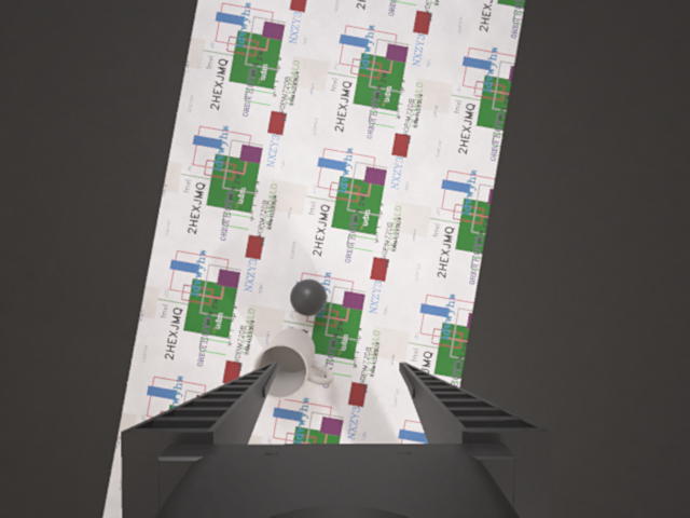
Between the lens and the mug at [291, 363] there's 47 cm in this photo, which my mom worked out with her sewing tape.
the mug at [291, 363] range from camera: 47 cm
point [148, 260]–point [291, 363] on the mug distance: 116.3 cm
